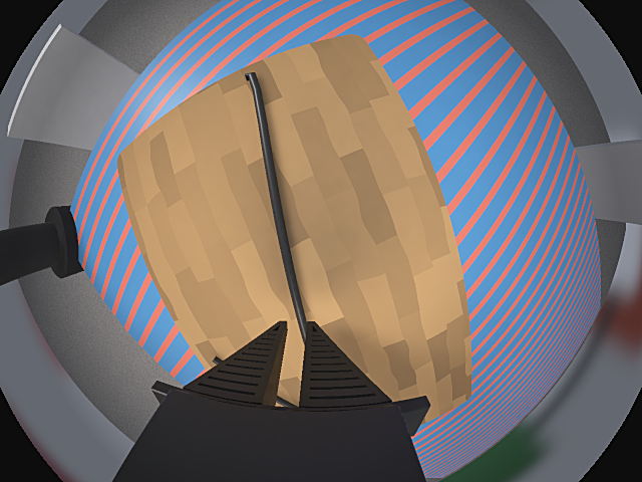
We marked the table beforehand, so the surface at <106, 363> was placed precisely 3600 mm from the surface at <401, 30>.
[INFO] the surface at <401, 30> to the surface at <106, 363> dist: 3600 mm
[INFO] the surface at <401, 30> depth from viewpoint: 154 mm
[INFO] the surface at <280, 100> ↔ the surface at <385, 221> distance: 143 mm
